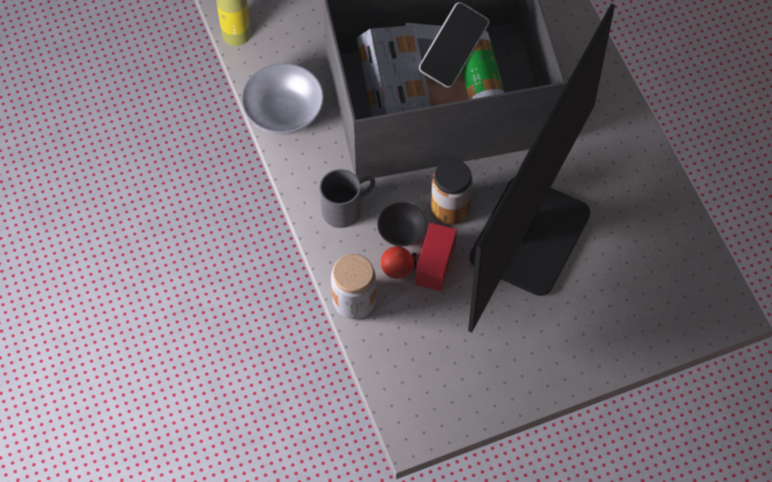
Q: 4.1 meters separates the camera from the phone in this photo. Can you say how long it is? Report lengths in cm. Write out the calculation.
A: Depth ≈ 410.0 cm, as given
Opposite edges: (433, 79), (474, 10)
Size in the image = sqrt((474 - 433)^2 + (79 - 10)^2) = 80 px
Focal length ≈ 1650 px
Actual size = depth * size in the image / focal length = 410.0 * 80 / 1650 = 19.9 cm
